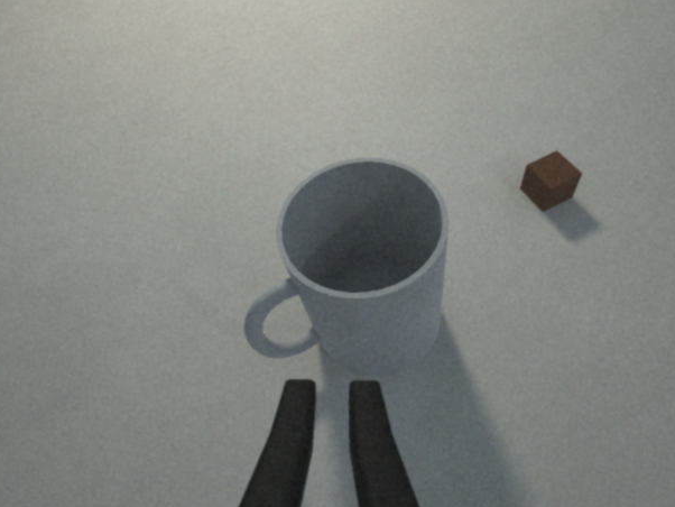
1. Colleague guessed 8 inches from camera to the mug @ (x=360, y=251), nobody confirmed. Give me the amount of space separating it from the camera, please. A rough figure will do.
Around 13 inches.
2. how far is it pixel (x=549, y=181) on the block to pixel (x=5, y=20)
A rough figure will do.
Around 29 inches.
